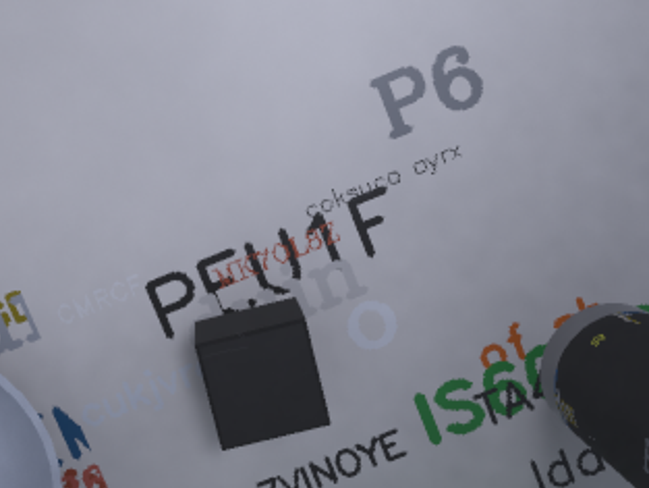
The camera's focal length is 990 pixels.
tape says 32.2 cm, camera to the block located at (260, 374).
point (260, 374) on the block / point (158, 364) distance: 5.1 cm
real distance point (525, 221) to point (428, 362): 6.1 cm
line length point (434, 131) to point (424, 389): 9.3 cm
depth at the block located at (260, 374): 32.2 cm
